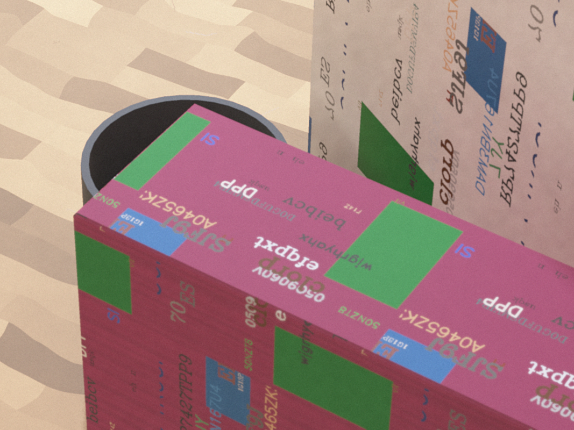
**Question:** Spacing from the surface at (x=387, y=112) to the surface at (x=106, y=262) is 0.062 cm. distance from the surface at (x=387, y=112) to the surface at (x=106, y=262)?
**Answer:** About 18.6 cm, going by the photo. Is 0.062 cm a typo?

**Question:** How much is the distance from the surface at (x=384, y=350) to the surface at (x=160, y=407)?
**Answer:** About 9.5 cm.

